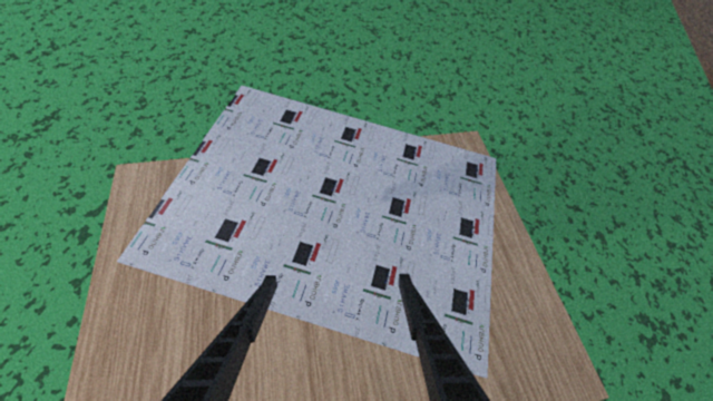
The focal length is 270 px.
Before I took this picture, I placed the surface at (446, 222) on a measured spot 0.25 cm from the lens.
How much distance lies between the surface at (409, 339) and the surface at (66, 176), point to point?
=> About 0.325 m apart.
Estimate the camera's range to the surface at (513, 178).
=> That's 0.283 m.
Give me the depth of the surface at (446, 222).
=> It looks closer to 0.251 m, so I'd double-check that 0.25 cm.
